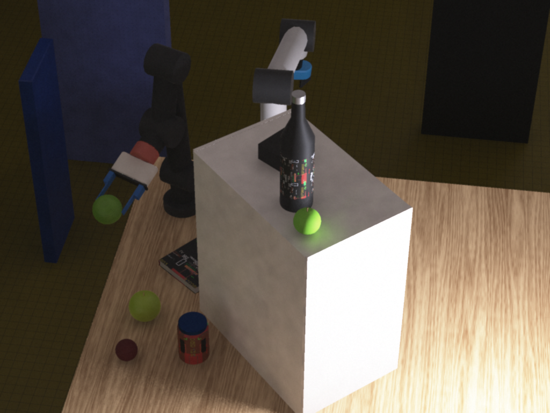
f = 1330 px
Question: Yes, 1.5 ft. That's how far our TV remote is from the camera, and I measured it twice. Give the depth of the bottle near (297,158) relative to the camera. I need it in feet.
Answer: 9.5 ft

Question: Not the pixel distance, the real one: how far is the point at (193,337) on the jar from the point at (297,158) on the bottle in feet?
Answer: 2.1 ft

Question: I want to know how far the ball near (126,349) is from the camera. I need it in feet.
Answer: 10.9 ft

